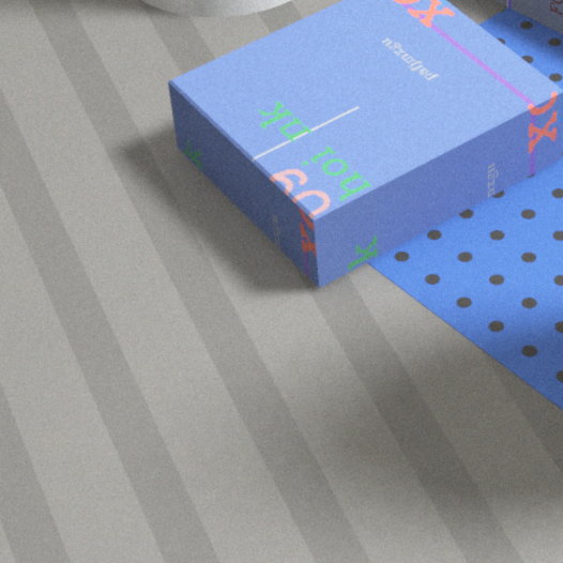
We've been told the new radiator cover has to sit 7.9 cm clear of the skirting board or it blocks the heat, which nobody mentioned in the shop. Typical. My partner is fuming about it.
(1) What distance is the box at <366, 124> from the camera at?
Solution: In camera coordinates, the box at <366, 124> has a depth of 53.5 cm.
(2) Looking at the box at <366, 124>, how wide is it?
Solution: Edge to edge, the box at <366, 124> spans 9.2 cm.
